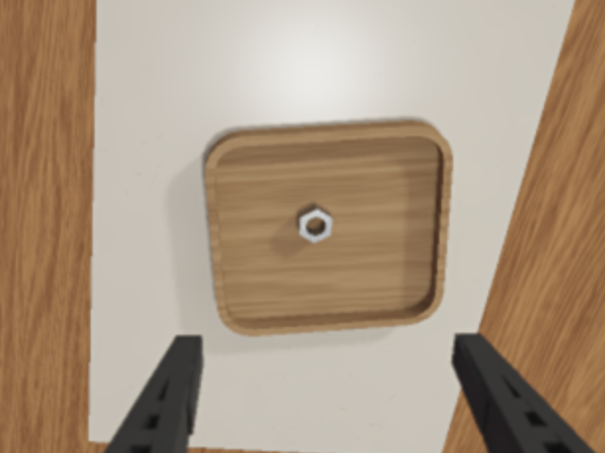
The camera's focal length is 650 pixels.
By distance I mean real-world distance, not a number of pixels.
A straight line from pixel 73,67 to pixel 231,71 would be 8.8 cm long.
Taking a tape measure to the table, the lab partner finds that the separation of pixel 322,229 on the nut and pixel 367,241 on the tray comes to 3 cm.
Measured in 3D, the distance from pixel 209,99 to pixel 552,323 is 26 cm.
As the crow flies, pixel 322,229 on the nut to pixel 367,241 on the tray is 3 cm.
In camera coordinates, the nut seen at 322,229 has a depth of 37.4 cm.
